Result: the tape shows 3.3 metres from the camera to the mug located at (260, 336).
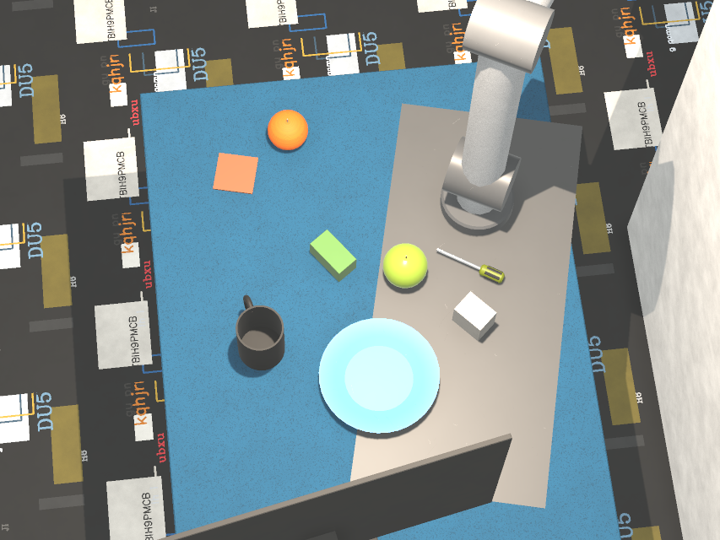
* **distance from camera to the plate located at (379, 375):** 3.28 metres
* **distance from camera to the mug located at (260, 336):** 3.3 metres
